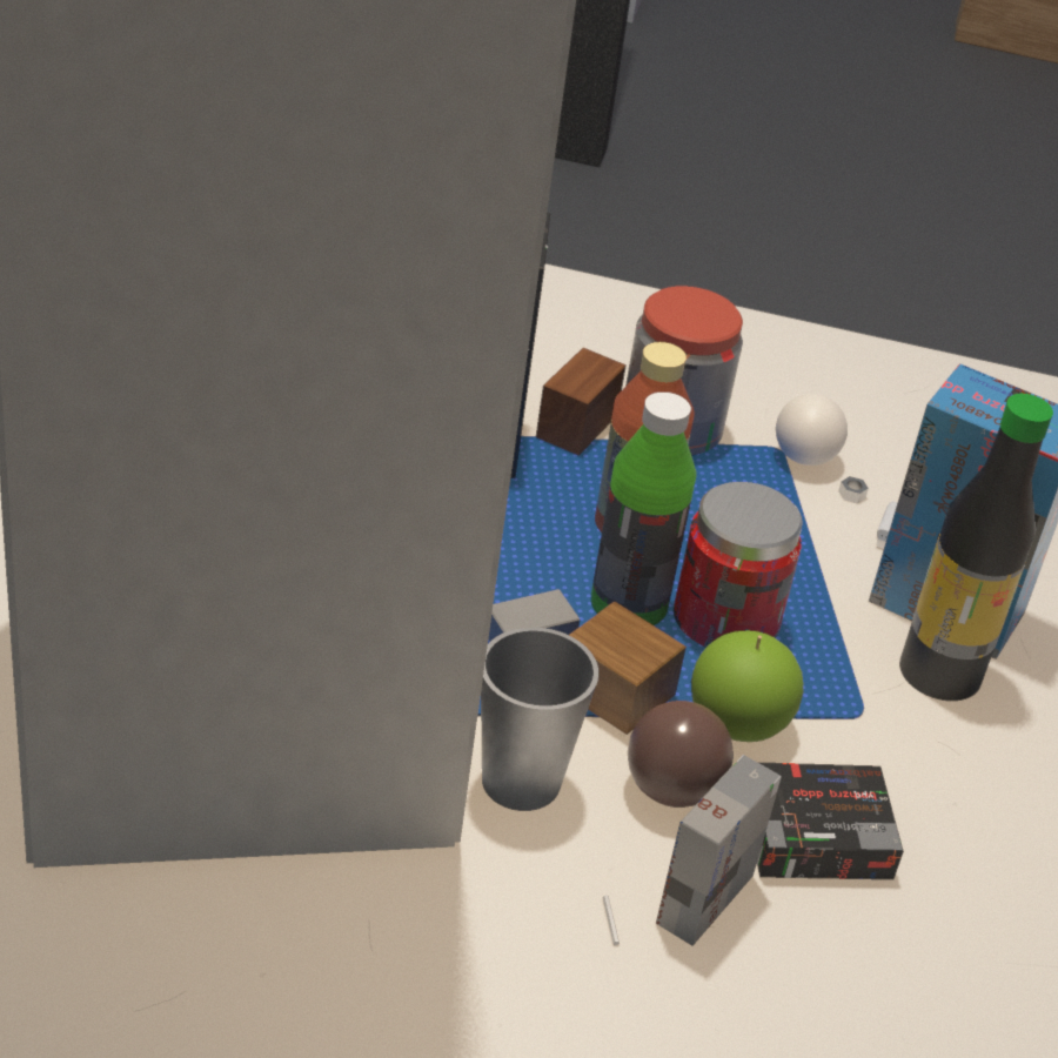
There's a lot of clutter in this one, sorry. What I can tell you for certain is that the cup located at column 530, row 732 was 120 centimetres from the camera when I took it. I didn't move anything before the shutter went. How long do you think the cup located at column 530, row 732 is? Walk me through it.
Distance = 120.0 cm (as stated)
Edge pixels: (522, 810), (547, 629)
Size in pixels = √((547 - 522)² + (810 - 629)²) = 183 px
Focal length ≈ 1930 px
Actual size = distance · size in pixels / focal length = 120.0 · 183 / 1930 = 11.4 cm
